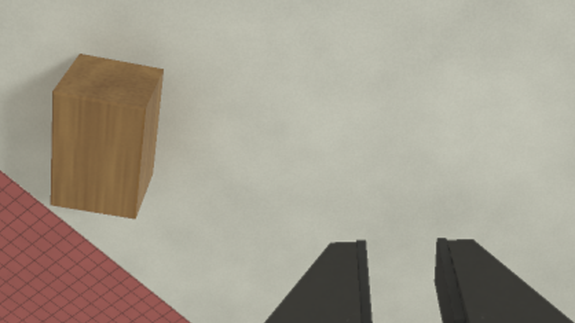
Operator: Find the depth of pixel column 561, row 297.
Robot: 31 centimeters
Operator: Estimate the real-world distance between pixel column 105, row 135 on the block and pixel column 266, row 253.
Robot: 9 centimeters
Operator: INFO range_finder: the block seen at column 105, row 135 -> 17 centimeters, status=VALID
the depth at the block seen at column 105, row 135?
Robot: 17 centimeters
